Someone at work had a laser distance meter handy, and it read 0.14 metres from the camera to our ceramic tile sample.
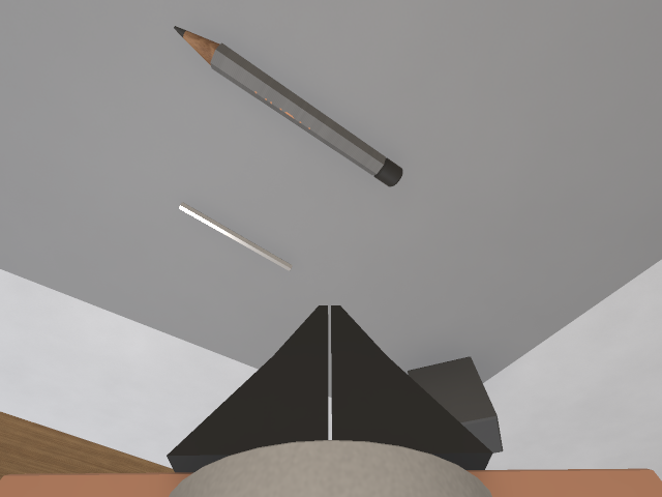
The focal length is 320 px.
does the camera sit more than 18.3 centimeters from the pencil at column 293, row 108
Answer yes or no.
No

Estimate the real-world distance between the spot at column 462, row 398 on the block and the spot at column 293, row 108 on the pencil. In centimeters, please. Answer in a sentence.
Measured point to point, the spot at column 462, row 398 on the block and the spot at column 293, row 108 on the pencil are 19 centimeters apart.

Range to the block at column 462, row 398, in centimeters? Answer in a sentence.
Along the camera's viewing axis, the block at column 462, row 398 is 19.8 centimeters out.

